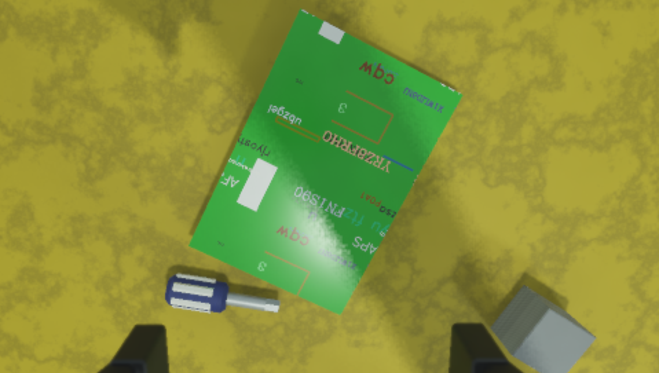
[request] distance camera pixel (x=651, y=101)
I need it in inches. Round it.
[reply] 15 inches.
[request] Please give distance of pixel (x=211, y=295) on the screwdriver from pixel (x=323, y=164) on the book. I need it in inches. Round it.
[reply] 5 inches.
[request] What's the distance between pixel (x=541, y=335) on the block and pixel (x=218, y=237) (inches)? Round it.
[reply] 9 inches.
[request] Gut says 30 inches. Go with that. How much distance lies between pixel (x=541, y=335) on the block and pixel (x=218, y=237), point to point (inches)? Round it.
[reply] 9 inches.
